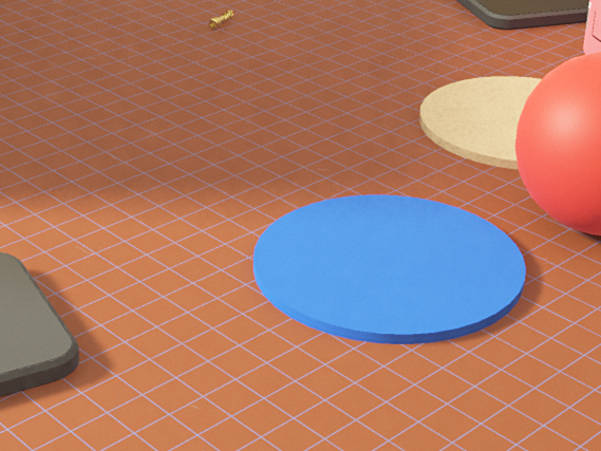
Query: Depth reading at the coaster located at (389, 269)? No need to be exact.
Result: Roughly 18in
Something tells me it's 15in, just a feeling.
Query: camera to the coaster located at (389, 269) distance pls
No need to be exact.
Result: Roughly 18in
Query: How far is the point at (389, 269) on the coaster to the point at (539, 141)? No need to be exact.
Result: Roughly 3in
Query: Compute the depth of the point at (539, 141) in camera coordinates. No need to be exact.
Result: Roughly 18in
